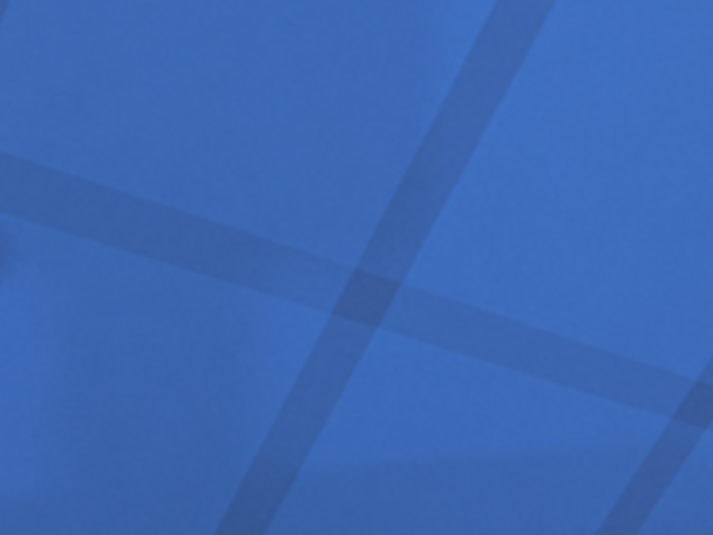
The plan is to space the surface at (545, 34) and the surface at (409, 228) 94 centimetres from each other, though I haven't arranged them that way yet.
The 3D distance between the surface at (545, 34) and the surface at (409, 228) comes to 2 centimetres.
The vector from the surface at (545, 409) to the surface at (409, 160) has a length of 3.1 centimetres.
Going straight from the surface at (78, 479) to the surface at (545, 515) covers 4.7 centimetres.
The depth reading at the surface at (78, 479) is 8.9 centimetres.
